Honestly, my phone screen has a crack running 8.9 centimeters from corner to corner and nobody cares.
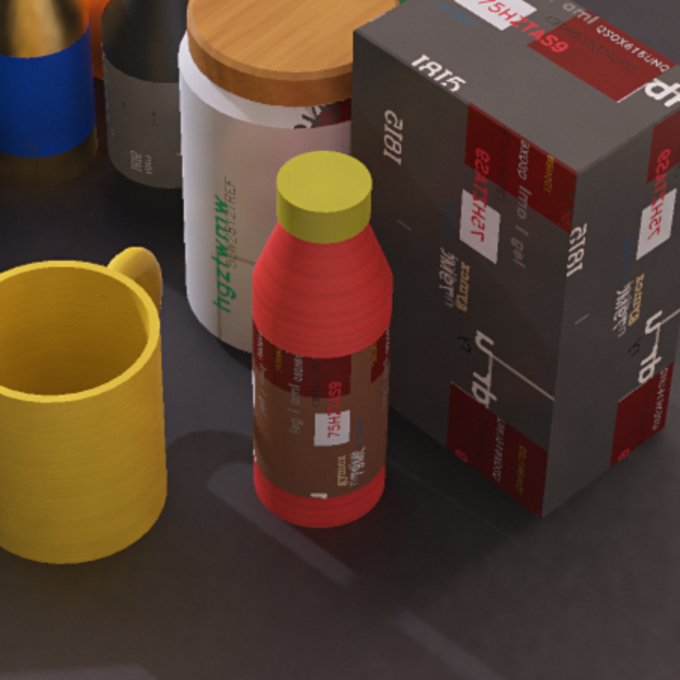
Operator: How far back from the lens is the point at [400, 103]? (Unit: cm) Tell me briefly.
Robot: Close to 82.9 centimeters.
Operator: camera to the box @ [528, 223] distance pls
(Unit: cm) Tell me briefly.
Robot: 80.8 centimeters, roughly.
